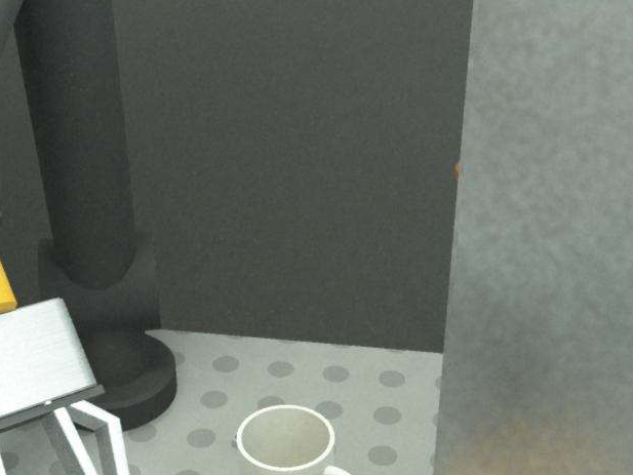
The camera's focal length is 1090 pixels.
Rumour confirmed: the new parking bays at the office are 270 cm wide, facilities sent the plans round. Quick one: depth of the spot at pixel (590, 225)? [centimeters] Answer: About 57.6 cm.
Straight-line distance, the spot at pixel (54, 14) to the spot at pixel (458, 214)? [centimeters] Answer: About 29.7 cm.
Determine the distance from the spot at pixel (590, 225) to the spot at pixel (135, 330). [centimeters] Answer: About 49.5 cm.
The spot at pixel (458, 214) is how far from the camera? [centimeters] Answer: About 65.2 cm.
